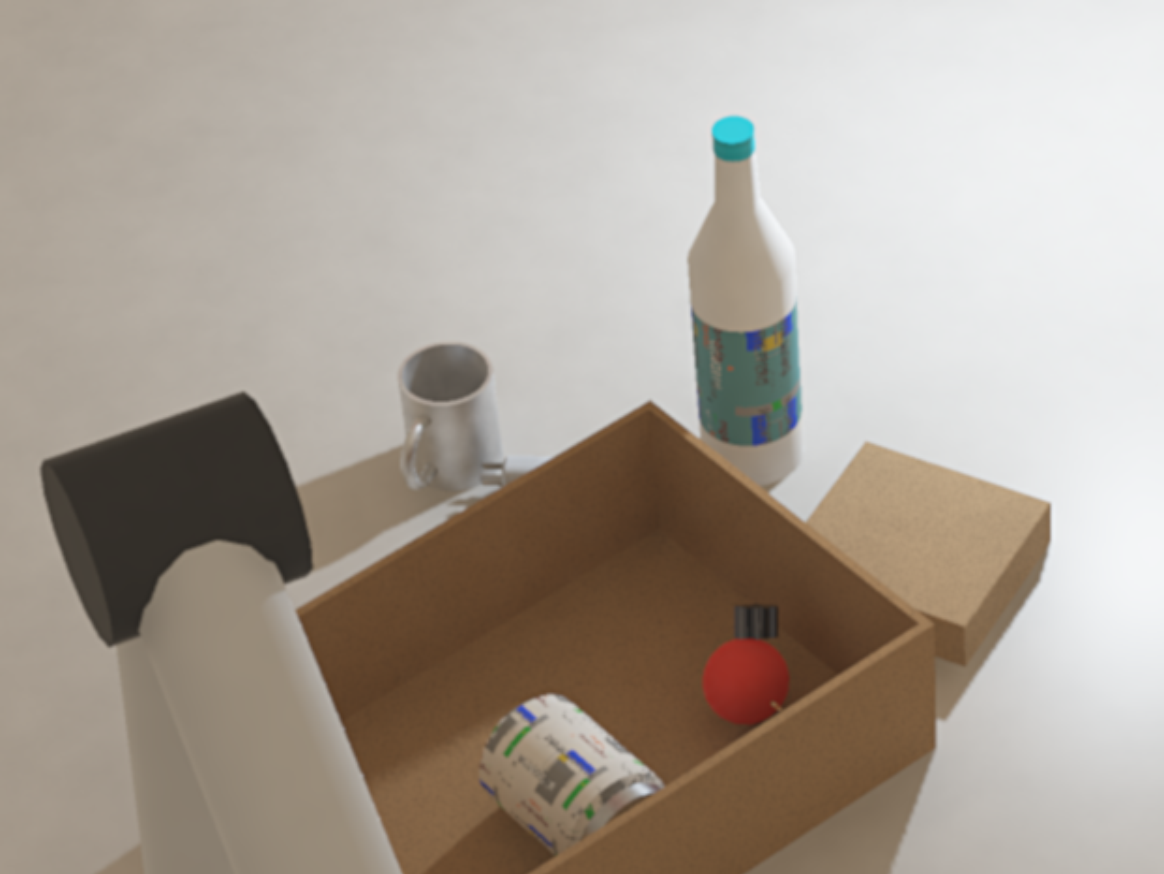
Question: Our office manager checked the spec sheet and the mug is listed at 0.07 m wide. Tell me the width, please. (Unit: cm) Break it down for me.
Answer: Actual size = 7.0 cm, as given
Answer: 7.0 cm
